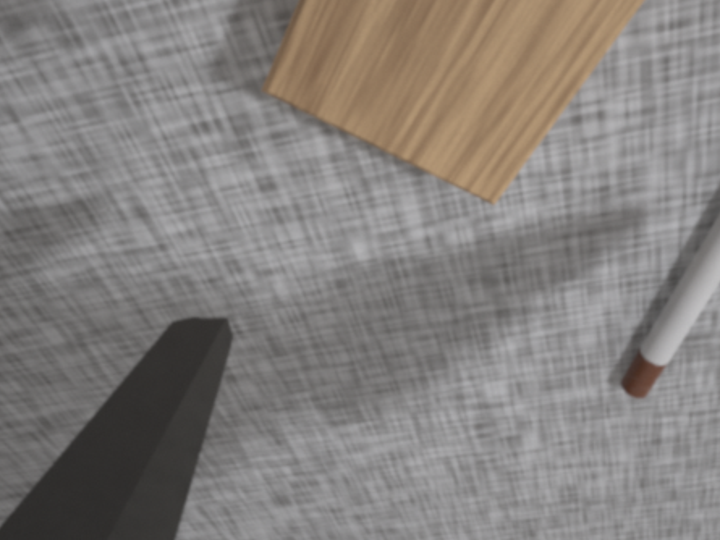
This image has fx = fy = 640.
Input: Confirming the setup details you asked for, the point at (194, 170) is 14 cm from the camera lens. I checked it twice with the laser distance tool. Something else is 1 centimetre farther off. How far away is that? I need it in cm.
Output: 15 centimetres.
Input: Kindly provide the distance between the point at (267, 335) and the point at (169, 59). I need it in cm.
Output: About 7.2 centimetres.
